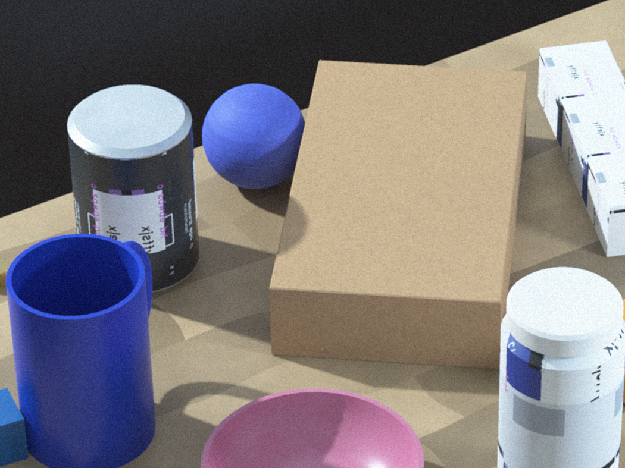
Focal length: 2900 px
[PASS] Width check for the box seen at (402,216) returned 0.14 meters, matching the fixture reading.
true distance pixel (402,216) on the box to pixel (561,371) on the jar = 0.26 meters.
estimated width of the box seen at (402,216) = 0.14 meters.
